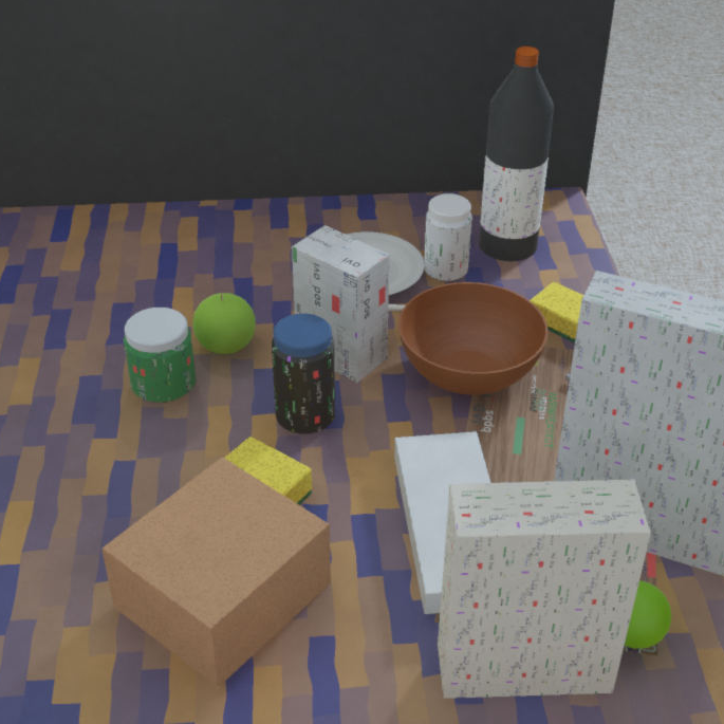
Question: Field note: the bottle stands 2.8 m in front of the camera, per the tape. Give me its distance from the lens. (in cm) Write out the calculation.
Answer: Depth ≈ 280.0 cm (your figure)
Answer: 280.0 cm
